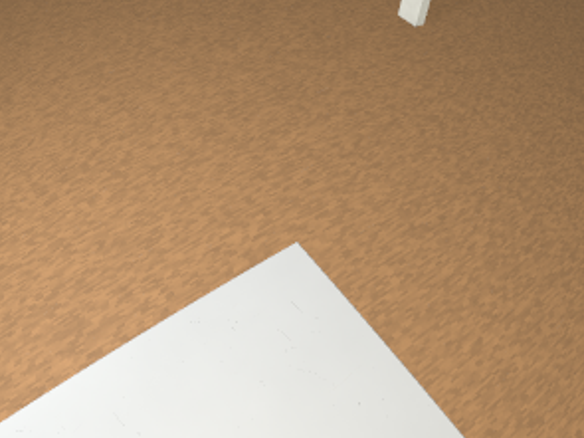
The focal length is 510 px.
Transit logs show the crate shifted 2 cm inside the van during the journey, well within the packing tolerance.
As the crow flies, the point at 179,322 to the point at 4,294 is 115 cm.
